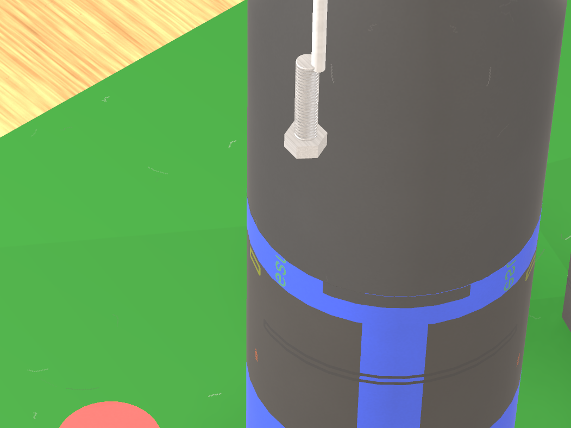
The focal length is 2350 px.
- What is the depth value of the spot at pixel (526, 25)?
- The z-distance from the camera to the spot at pixel (526, 25) is 62.3 cm.
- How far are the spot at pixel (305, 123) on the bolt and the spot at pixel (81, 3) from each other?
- Going straight from the spot at pixel (305, 123) on the bolt to the spot at pixel (81, 3) covers 201.6 cm.
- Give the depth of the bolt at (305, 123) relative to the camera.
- Measured from the camera, the bolt at (305, 123) is 39 cm away.
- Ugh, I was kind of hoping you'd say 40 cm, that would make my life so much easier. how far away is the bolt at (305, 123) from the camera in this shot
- The camera sees the bolt at (305, 123) at a depth of 39 cm.
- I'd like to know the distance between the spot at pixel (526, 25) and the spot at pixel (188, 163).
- Going straight from the spot at pixel (526, 25) to the spot at pixel (188, 163) covers 32.9 cm.
